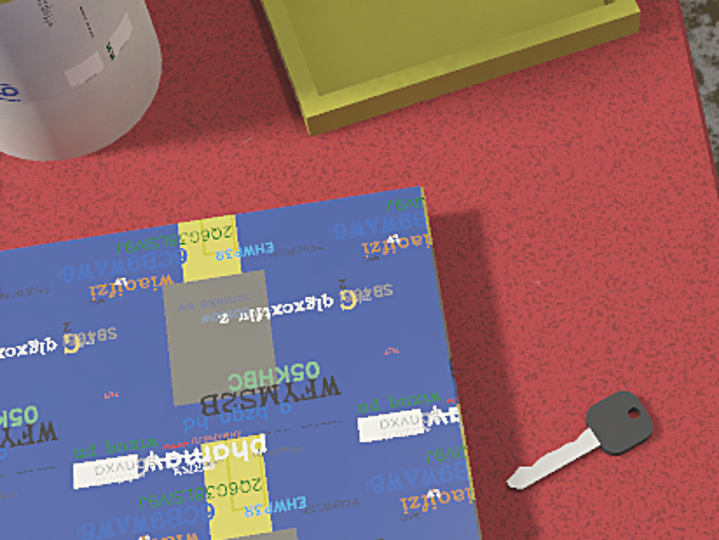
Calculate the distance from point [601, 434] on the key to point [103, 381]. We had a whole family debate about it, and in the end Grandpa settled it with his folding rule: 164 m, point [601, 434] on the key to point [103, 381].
Roughly 164 mm. The 164 m figure must have the wrong number or unit.

